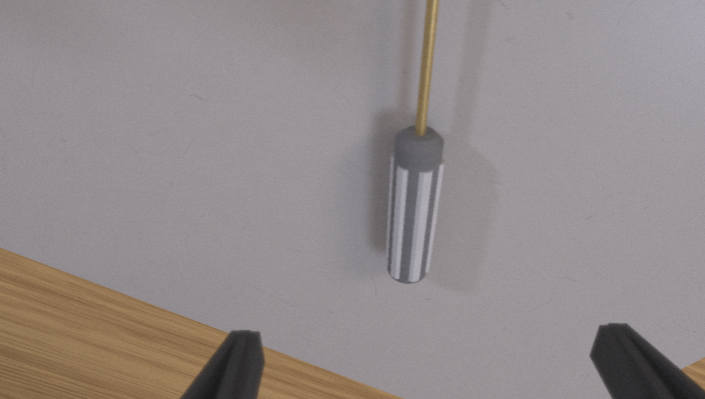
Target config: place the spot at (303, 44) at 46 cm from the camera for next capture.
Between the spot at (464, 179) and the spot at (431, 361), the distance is 12.4 cm.
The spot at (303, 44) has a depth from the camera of 15.2 cm.
